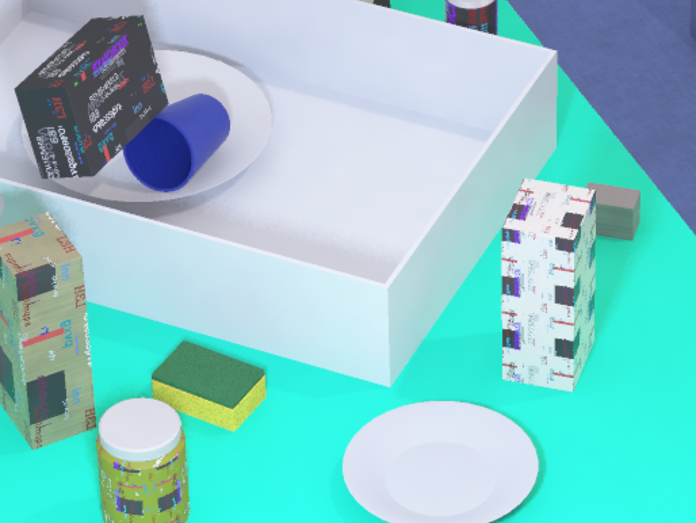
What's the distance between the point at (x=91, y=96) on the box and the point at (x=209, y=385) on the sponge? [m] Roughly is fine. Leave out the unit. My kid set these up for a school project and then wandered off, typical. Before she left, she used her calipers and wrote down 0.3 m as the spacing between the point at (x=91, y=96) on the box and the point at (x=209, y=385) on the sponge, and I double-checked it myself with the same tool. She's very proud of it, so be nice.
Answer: 0.3
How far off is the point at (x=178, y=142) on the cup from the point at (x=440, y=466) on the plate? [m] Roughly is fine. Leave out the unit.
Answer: 0.5
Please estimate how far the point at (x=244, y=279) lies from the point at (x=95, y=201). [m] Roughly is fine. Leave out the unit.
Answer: 0.3
